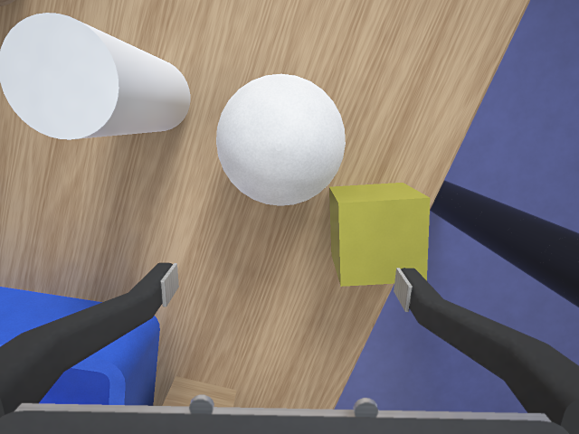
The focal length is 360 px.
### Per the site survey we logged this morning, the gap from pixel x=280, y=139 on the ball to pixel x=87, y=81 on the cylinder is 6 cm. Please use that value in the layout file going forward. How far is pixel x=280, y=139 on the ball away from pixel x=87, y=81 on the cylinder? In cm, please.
6 centimeters

